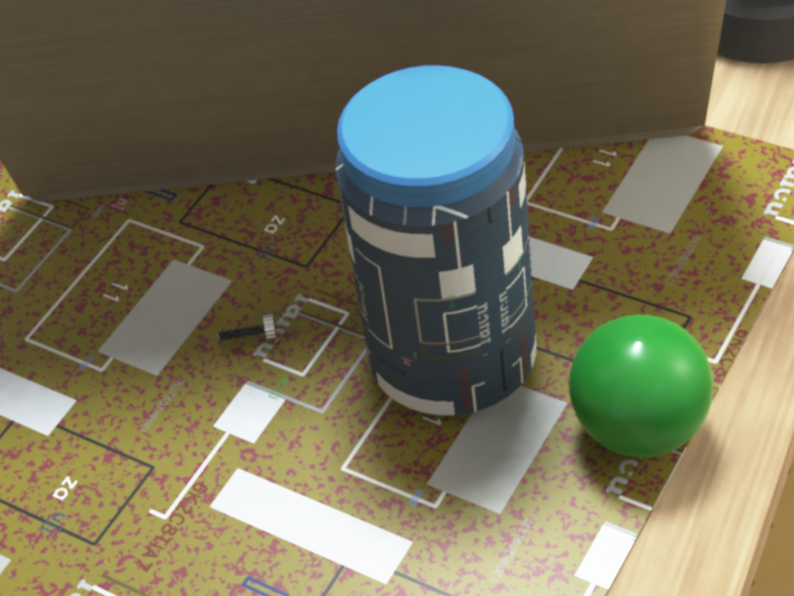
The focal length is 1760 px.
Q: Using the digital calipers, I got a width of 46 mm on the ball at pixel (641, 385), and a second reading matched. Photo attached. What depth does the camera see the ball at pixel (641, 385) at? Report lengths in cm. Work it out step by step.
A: Real size ≈ 4.6 cm (your figure)
Edges: (569, 386), (712, 386)
Size in the image = 712 − 569 = 143 px
Depth = focal length × real size / size in the image = 1760 × 4.6 / 143 = 56.6 cm
